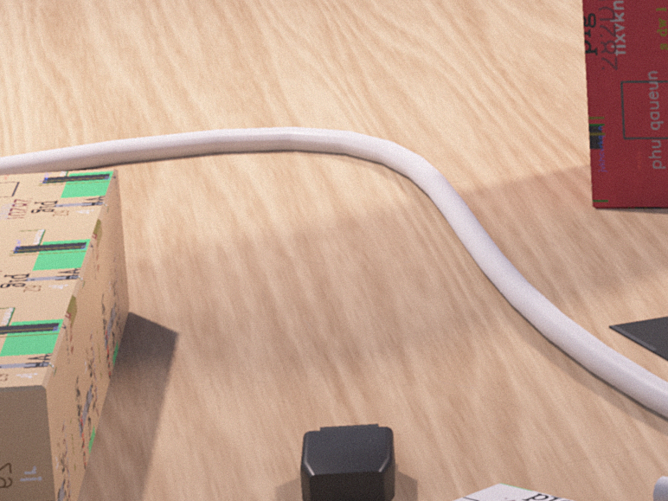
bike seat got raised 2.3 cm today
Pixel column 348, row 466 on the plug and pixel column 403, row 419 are 6.2 cm apart.
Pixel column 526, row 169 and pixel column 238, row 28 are 26.1 cm apart.
